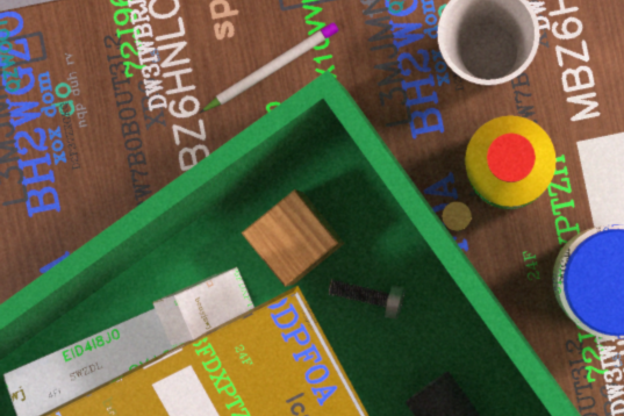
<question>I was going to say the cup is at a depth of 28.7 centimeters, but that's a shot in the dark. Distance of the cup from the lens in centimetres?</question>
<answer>The cup sits 103.7 centimetres from the camera.</answer>
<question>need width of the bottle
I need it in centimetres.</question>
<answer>For the bottle, the width is 5.7 centimetres.</answer>
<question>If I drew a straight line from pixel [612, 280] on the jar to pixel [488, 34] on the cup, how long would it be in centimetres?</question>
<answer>In the real scene, pixel [612, 280] on the jar and pixel [488, 34] on the cup are separated by 21.6 centimetres, point to point.</answer>
